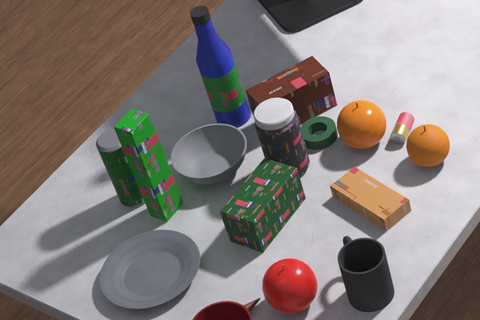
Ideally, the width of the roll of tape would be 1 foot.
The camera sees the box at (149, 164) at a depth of 6.6 feet.
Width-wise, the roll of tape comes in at 0.2 feet.
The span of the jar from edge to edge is 0.2 feet.
